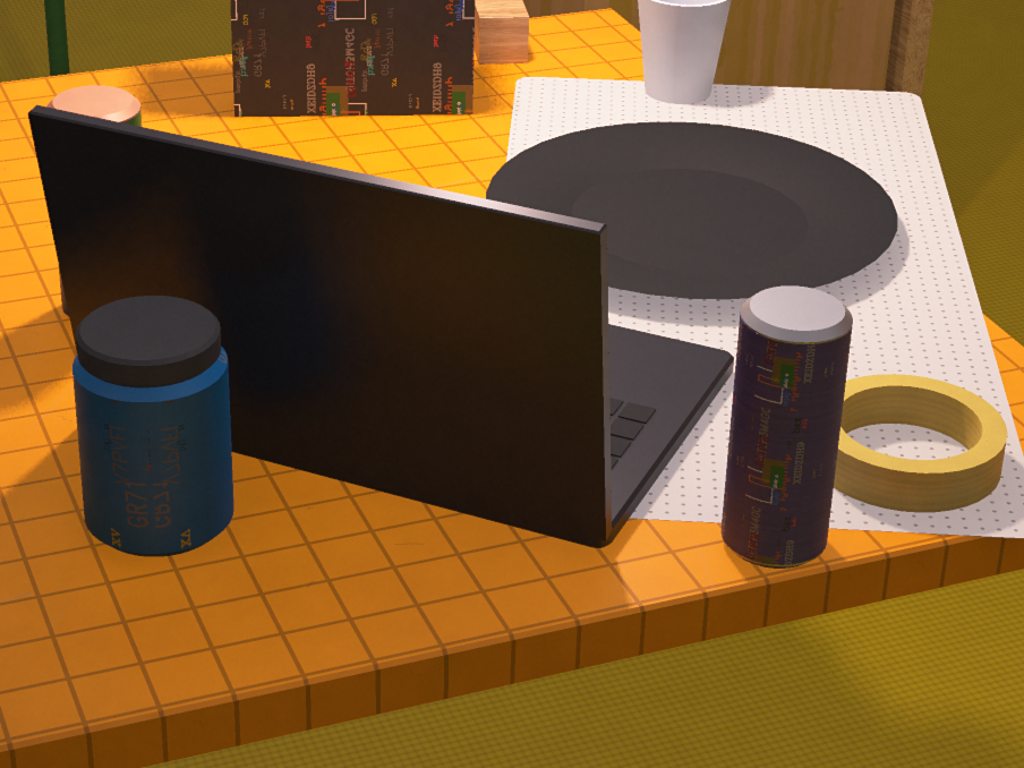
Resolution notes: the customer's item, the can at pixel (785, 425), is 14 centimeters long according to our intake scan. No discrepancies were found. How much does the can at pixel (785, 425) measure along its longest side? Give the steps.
Real size ≈ 14.0 cm (your figure)
Answer: 14.0 cm
